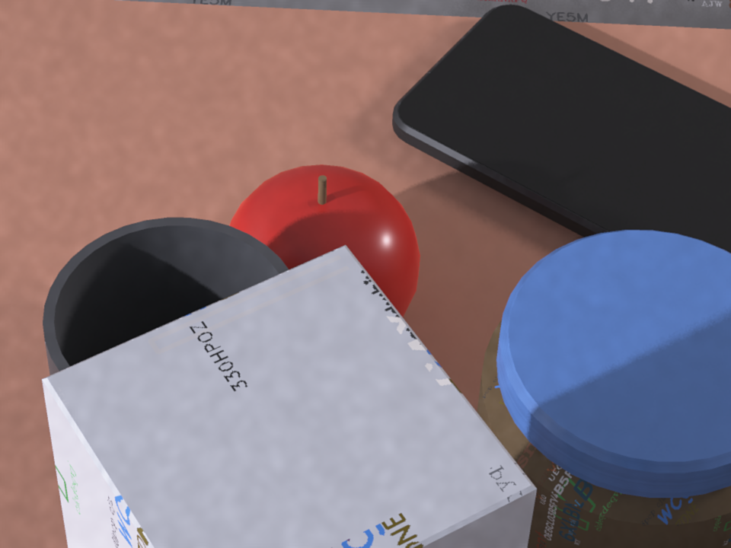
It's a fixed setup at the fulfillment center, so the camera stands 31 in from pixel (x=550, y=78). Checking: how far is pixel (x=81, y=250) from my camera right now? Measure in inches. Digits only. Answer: 24
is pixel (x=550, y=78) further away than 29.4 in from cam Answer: yes
